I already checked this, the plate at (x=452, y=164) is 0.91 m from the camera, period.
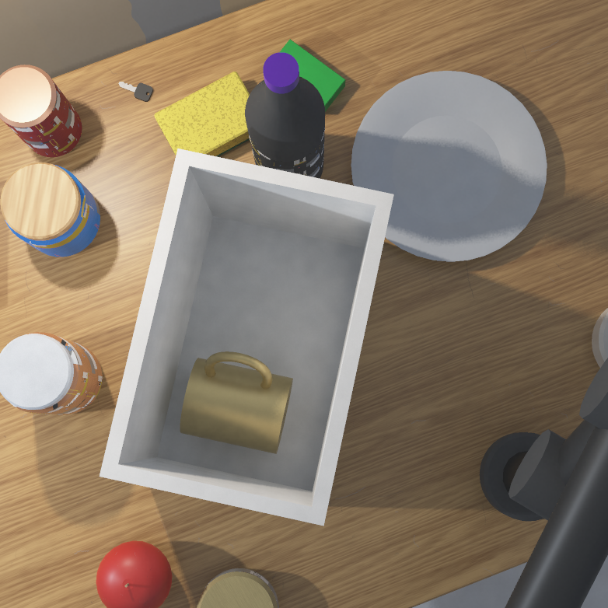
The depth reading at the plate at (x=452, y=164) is 0.91 m.
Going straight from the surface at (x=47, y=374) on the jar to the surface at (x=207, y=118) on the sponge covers 0.27 m.
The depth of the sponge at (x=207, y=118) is 0.89 m.
